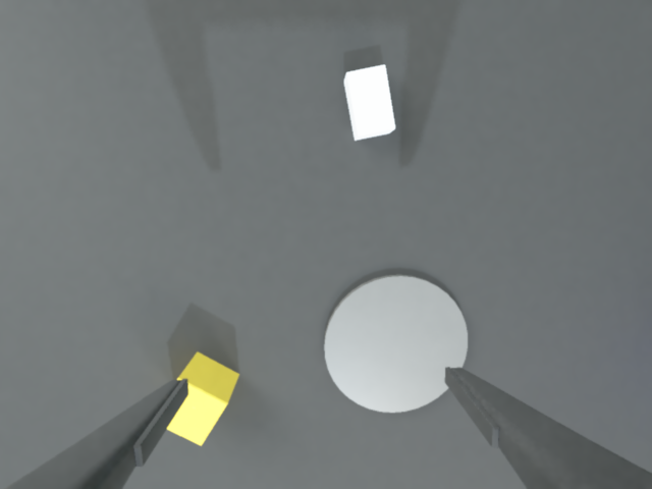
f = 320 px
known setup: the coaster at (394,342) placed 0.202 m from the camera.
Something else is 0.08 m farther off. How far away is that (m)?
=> Going by the figure you gave, it's 0.282 m.
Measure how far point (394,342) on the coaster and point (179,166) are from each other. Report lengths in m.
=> A straight line from point (394,342) on the coaster to point (179,166) would be 0.167 m long.
